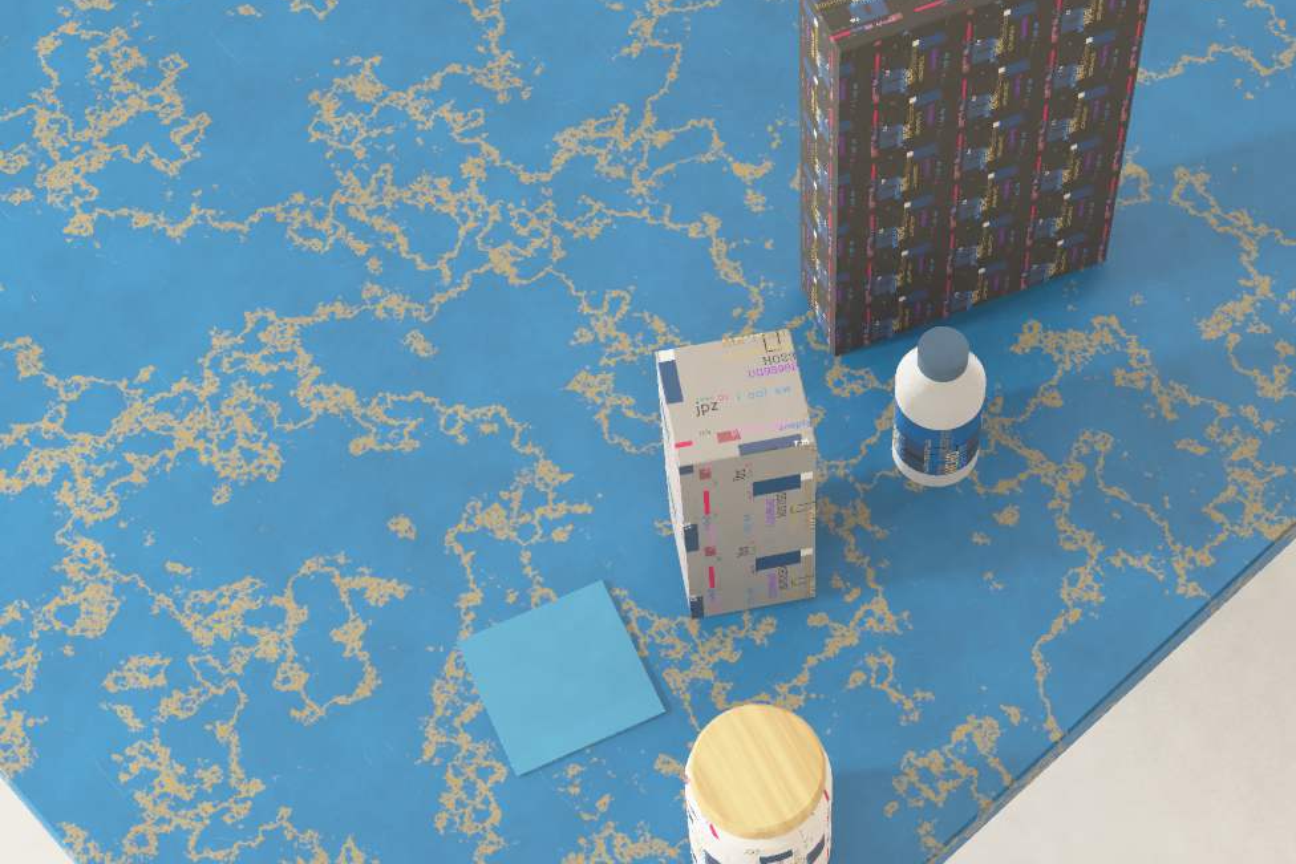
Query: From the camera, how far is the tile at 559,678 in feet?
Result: 5.6 feet.
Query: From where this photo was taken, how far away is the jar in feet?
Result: 5.1 feet.
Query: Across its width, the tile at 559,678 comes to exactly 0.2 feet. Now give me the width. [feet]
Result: 0.2 feet.
